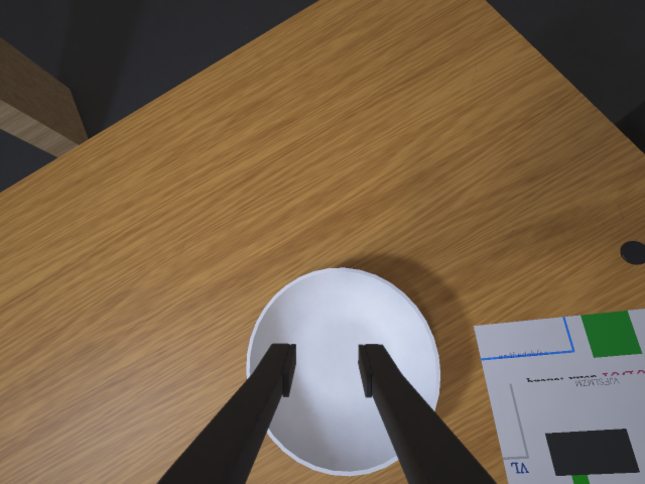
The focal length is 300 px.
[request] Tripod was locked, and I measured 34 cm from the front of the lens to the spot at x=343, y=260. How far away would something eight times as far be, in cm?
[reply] 272
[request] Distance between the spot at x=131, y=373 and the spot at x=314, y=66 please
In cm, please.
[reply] 44.5
